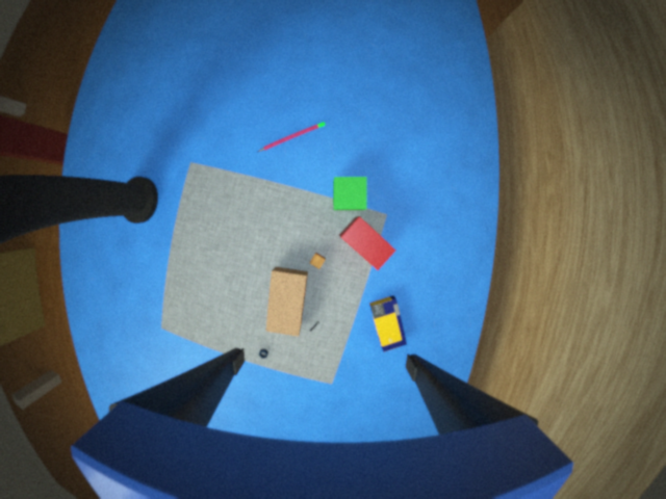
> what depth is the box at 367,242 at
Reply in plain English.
The box at 367,242 is at a depth of 14.9 inches.
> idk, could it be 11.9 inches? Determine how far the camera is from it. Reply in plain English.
The scene depth at the box at 367,242 is 14.9 inches.
